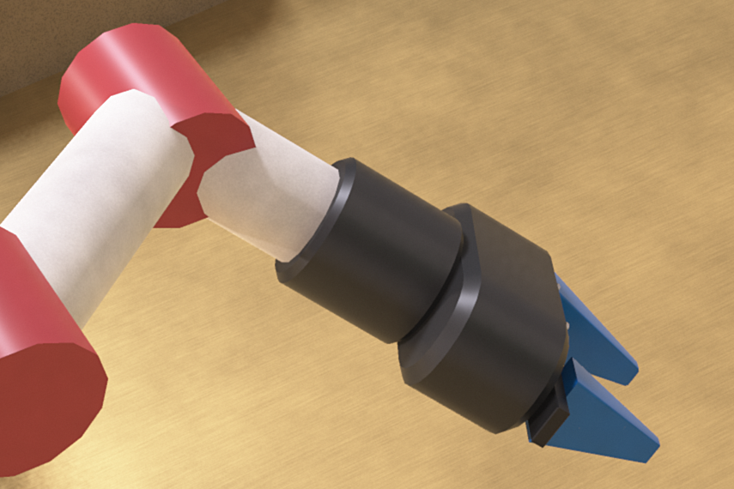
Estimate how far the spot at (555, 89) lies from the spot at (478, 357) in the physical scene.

40.7 cm

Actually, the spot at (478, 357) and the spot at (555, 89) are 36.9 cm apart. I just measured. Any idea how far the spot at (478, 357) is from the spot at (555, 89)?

36.9 cm

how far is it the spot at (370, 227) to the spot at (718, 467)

24.2 cm

